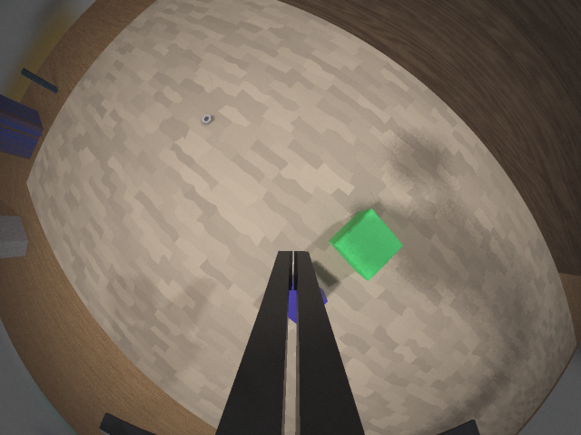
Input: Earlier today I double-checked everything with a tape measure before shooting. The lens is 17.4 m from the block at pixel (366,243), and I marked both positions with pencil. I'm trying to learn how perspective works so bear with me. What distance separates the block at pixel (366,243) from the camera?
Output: That 17.4 m doesn't fit this picture. I'd estimate 17.4cm.
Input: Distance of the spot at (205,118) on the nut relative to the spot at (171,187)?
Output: 8.4cm
